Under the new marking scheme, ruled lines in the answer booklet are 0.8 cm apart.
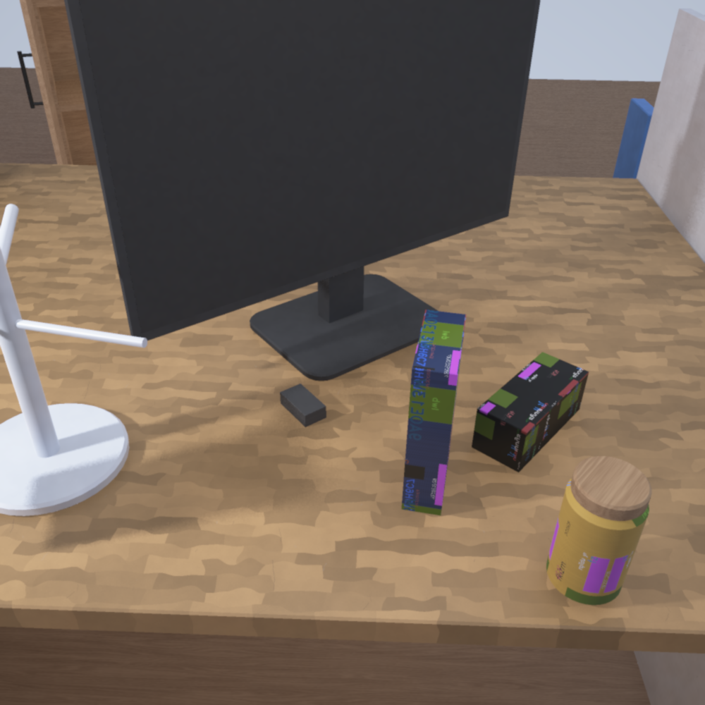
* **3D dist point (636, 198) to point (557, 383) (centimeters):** 70.1
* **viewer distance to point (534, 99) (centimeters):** 440.2
